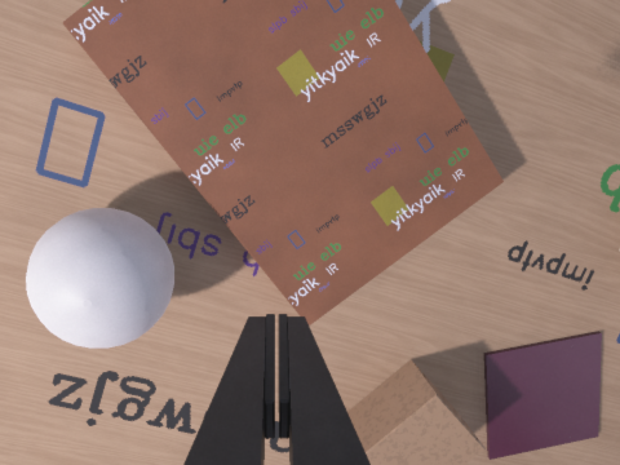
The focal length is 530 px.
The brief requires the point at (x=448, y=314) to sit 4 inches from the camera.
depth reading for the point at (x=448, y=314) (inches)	14
